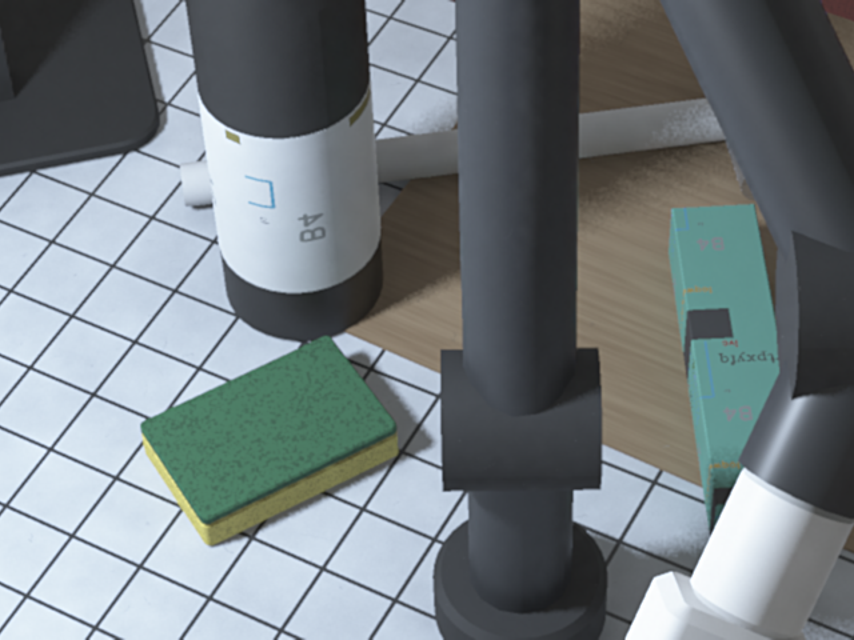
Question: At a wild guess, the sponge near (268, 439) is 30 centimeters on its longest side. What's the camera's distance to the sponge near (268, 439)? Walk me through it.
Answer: Physical size ≈ 11.7 cm
Edge pixels: (168, 487), (370, 389)
Size in the image = √((370 − 168)² + (487 − 389)²) = 225 px
Focal length ≈ 2390 px
Distance = focal length × physical size / size in the image = 2390 × 11.7 / 225 = 124.3 cm
